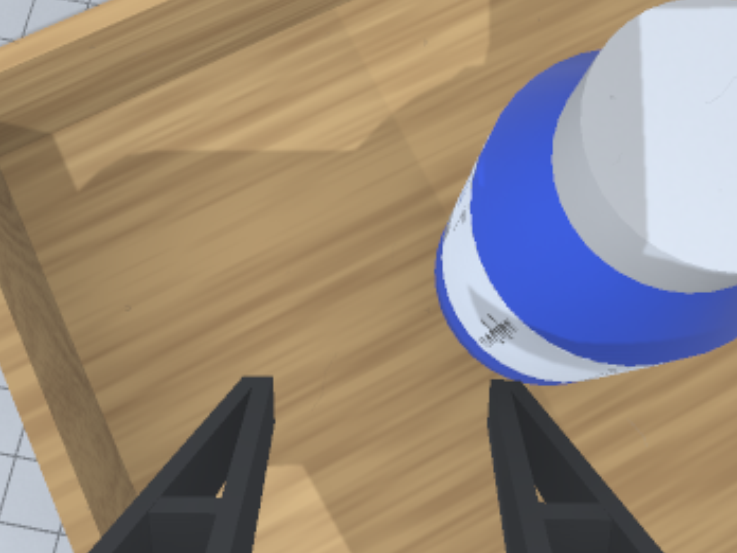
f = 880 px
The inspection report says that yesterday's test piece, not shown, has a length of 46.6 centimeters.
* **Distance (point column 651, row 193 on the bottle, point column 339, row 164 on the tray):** 9.8 centimeters
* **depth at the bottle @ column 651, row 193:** 8.7 centimeters
